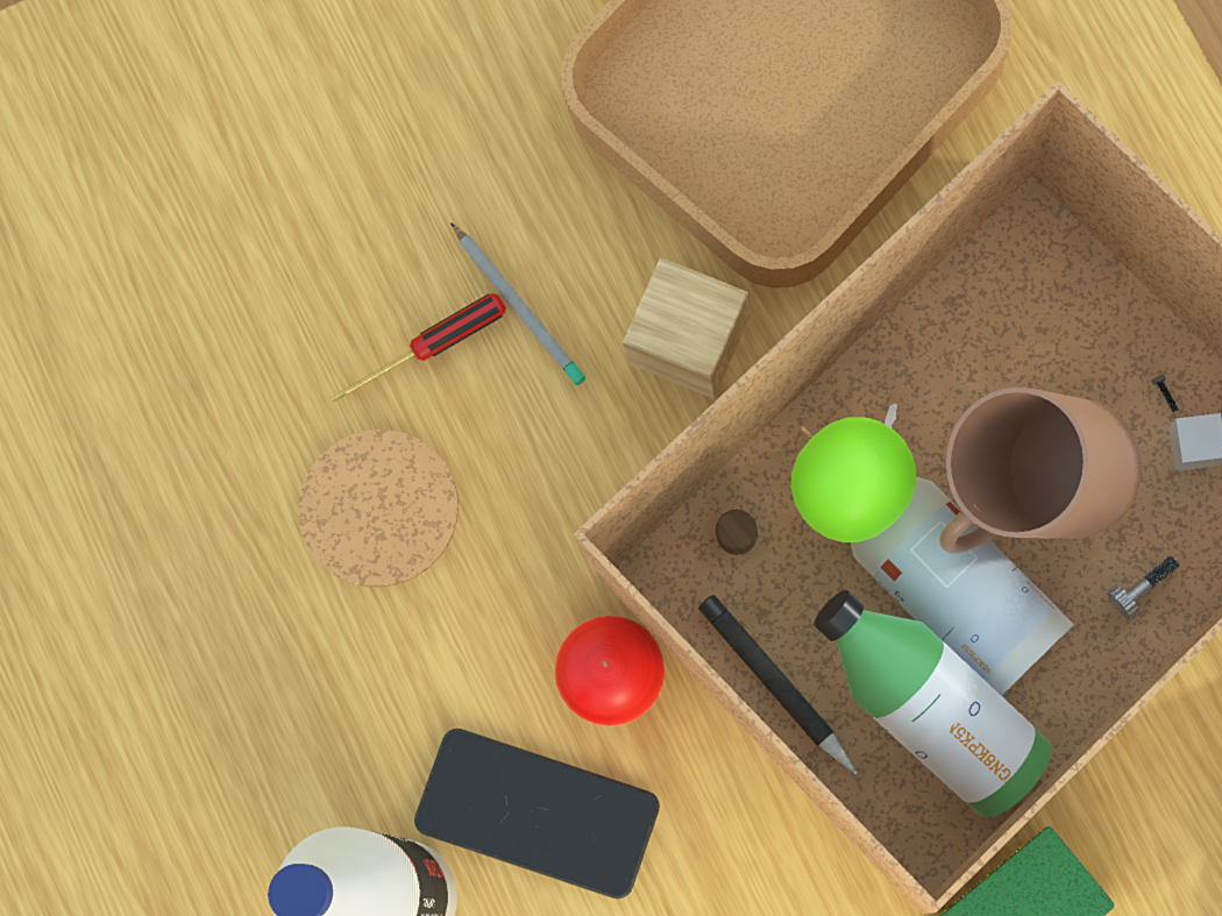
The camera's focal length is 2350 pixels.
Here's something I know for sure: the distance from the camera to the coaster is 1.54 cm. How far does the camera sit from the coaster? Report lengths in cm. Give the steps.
1.54 cm can't be right, so I'll go by the picture.
True span ≈ 10.3 cm
Edge pixels: (321, 564), (434, 452)
Apparent span = √((434 − 321)² + (564 − 452)²) = 159 px
Depth = focal length × true span / apparent span = 2350 × 10.3 / 159 = 152.2 cm
